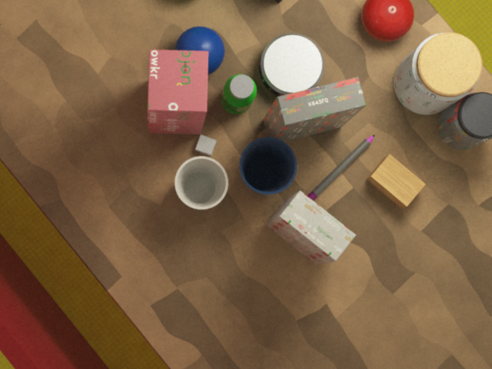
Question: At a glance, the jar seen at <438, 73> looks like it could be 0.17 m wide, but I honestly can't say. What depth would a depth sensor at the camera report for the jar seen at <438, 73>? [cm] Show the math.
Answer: Real size ≈ 8.4 cm
Endpoints: (419, 45), (456, 101)
Size in pixels = √((456 - 419)² + (101 - 45)²) = 67 px
Focal length ≈ 1220 px
Depth = focal length × real size / size in pixels = 1220 × 8.4 / 67 = 153.0 cm
